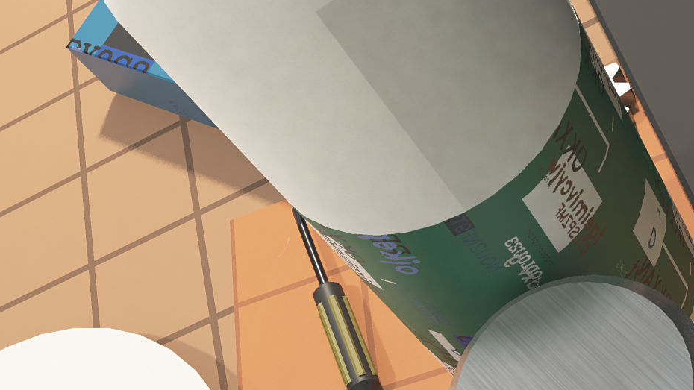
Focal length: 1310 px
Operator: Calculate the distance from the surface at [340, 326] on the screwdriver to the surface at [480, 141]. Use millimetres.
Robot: About 206 millimeters.
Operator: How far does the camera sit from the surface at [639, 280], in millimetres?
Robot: Looks like 365 millimeters.
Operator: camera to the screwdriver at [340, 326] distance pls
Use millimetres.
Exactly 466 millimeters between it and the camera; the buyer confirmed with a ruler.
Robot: 466 millimeters from the camera.
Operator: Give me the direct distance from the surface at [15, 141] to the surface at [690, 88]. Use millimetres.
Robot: It comes to 328 millimeters.
